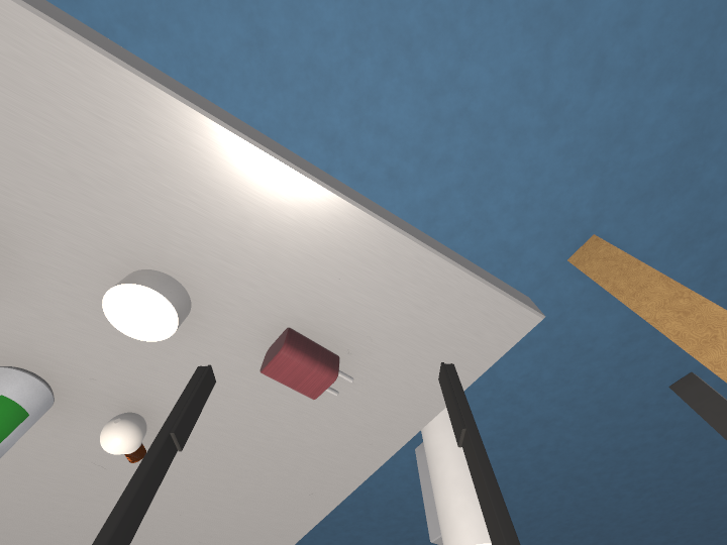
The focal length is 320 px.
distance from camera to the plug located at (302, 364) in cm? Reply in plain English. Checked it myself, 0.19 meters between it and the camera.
The range from the camera to the plug located at (302, 364) is 19 cm.
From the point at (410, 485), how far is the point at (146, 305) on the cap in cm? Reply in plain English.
A string stretched from the point at (146, 305) on the cap to the point at (410, 485) would measure 184.2 cm.
